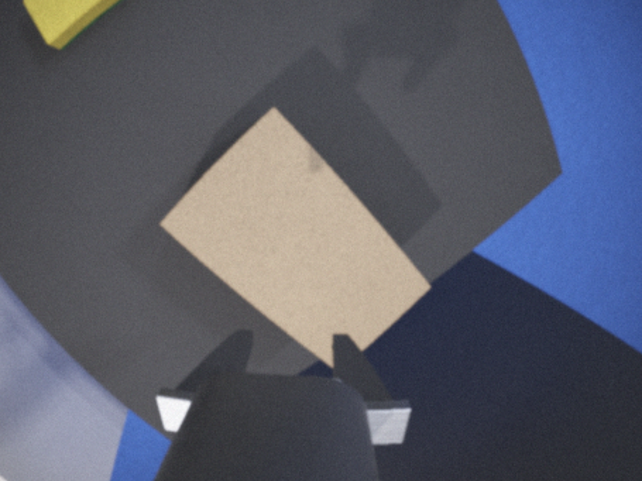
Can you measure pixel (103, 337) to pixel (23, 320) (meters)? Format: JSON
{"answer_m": 0.31}

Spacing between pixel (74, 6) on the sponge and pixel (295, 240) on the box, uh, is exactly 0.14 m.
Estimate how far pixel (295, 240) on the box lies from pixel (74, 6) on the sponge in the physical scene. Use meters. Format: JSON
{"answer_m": 0.14}

